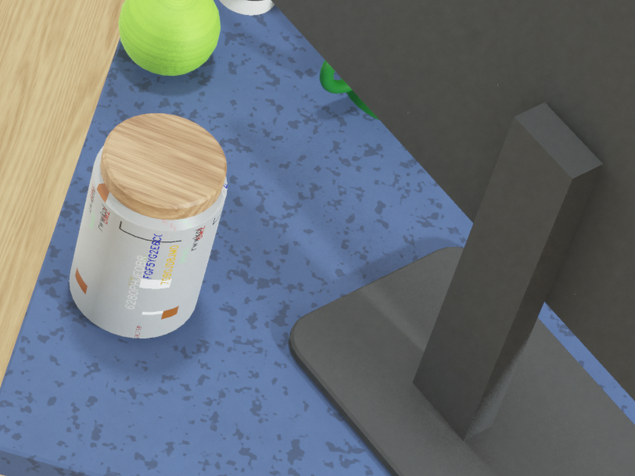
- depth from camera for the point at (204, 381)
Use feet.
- Approximately 6.2 ft.
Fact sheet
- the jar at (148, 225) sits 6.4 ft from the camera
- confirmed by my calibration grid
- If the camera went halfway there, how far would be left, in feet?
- That would be 3.2 ft.
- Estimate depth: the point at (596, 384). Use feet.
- That's 6.9 ft.
